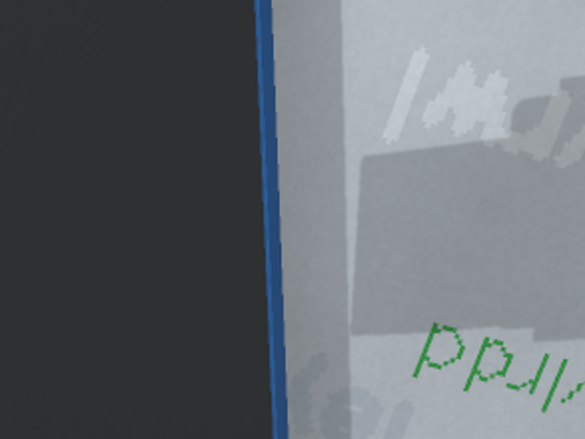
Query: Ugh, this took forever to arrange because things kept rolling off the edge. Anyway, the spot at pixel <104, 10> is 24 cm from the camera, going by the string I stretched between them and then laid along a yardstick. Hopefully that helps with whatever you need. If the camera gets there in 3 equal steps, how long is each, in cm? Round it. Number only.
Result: 8
